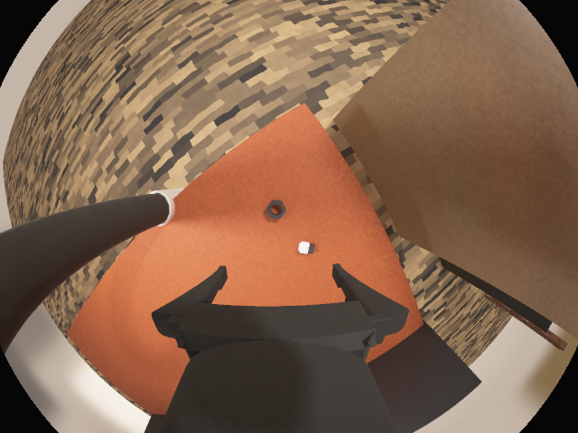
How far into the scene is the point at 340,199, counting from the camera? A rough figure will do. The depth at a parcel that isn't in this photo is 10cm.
45cm
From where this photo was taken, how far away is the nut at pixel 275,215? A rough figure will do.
43cm
